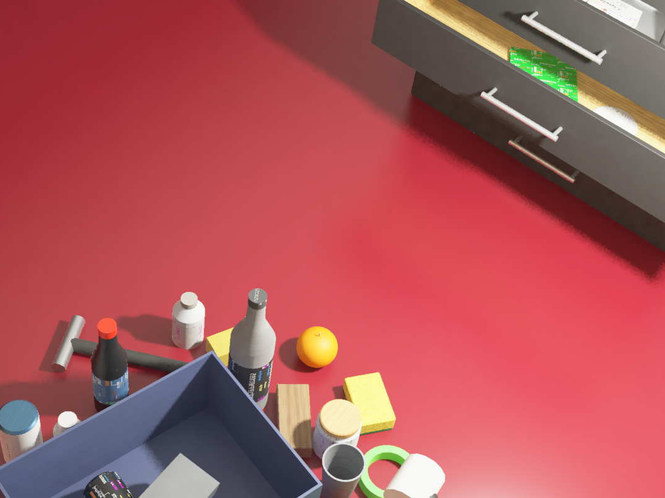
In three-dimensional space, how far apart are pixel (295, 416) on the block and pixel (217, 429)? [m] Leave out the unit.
0.14

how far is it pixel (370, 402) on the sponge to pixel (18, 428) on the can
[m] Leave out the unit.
0.61

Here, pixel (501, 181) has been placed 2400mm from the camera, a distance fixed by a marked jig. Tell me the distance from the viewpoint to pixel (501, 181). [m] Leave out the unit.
2.4

